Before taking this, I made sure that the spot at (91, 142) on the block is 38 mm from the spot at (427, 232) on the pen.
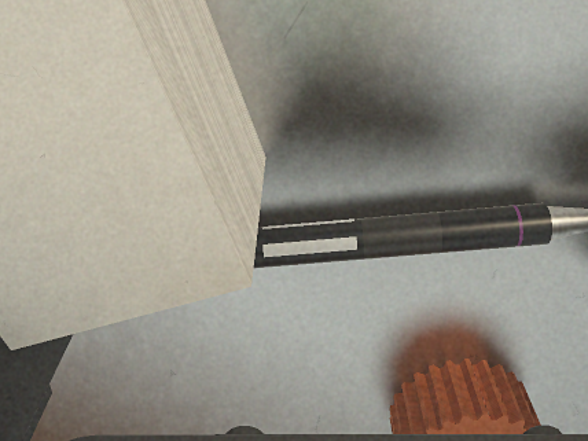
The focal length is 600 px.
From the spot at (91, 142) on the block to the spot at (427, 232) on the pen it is 38 mm.
